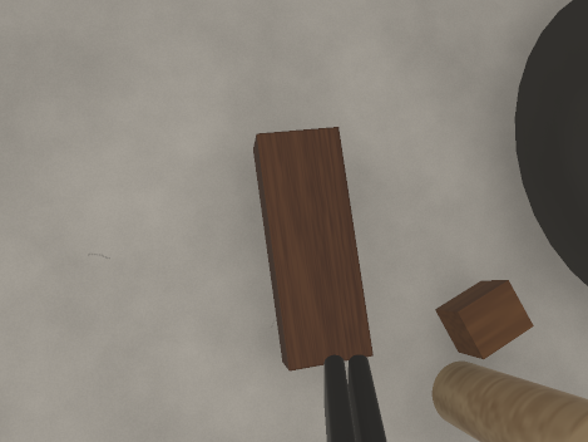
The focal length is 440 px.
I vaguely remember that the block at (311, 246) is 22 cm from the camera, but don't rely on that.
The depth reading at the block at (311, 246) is 18.9 cm.
